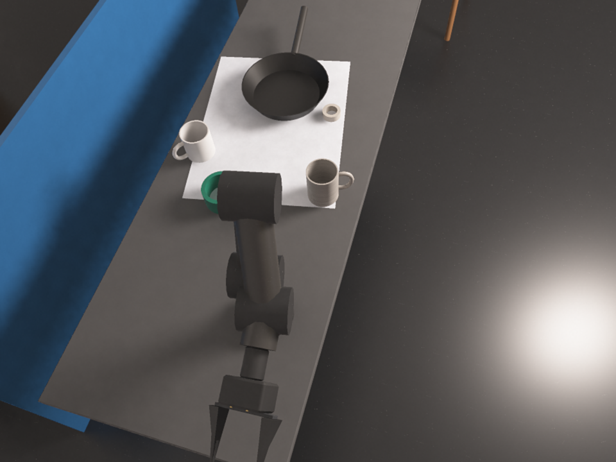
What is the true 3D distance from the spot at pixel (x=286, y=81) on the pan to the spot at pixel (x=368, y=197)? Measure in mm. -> About 923 millimeters.
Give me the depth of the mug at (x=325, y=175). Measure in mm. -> Depth: 1290 millimeters.
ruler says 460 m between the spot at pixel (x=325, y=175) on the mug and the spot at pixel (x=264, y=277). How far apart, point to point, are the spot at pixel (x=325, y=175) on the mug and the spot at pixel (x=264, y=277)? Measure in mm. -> 460 m can't be right. It looks like about 459 millimeters.
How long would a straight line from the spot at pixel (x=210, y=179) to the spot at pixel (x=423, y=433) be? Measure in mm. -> 1170 millimeters or so.
